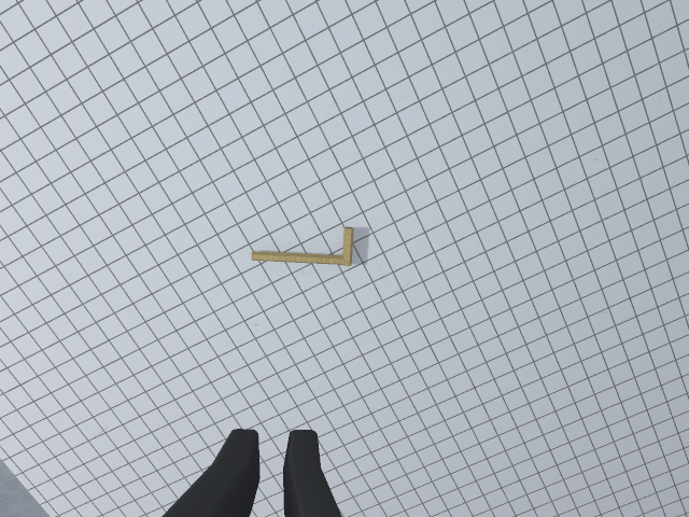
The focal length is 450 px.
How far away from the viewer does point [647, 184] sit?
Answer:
343 millimeters
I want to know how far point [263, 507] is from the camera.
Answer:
420 millimeters
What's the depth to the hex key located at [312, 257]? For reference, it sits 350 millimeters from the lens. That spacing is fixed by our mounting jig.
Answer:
350 millimeters
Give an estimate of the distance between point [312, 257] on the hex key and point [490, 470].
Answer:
257 millimeters
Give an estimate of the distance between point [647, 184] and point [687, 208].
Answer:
39 millimeters
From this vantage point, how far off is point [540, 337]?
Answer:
378 millimeters
